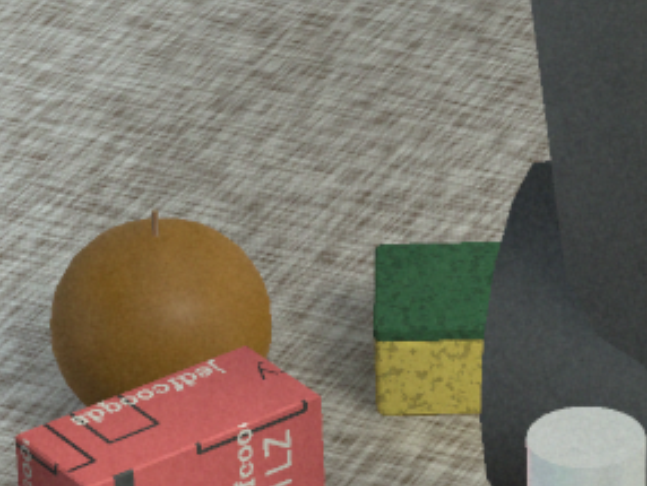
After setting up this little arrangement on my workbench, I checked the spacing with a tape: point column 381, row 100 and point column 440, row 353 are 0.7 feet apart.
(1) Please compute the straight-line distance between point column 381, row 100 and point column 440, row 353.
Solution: It comes to 0.7 feet.
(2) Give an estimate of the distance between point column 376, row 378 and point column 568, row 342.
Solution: I get 1 foot.
